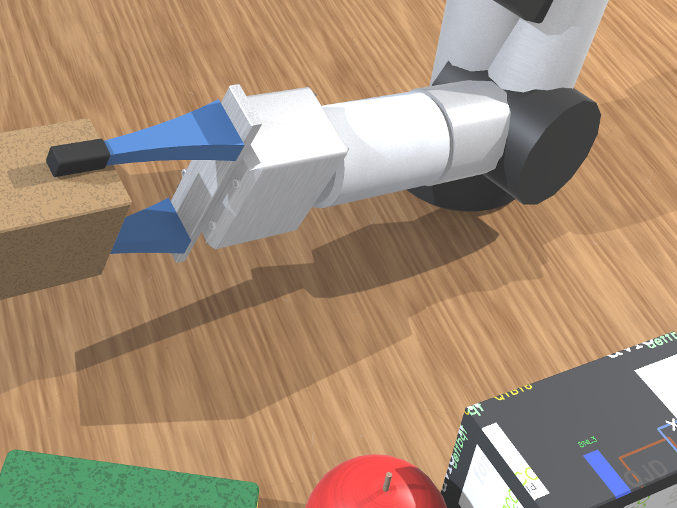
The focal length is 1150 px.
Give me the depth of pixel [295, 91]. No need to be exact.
The depth is 56 cm.
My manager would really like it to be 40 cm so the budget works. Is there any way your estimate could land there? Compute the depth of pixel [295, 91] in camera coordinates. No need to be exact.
That's 56 cm.
